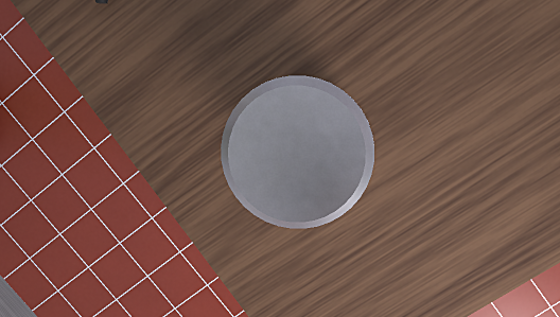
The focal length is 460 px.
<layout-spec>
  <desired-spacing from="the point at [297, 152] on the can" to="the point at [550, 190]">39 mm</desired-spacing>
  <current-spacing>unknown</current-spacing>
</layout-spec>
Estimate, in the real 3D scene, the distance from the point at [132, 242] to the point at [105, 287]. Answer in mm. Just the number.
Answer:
43
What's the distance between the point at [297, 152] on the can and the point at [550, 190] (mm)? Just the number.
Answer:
207
